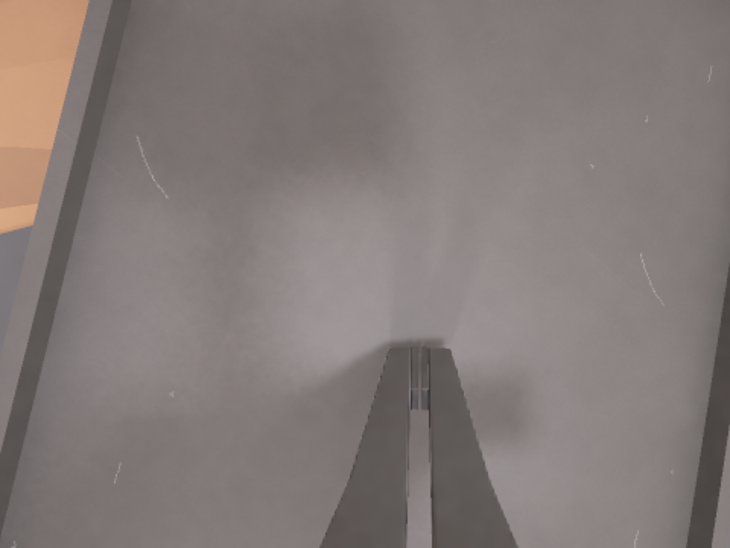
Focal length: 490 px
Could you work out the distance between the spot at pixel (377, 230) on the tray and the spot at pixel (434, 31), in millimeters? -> 59
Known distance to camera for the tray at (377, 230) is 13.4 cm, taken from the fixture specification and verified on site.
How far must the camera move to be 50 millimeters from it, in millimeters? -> 84
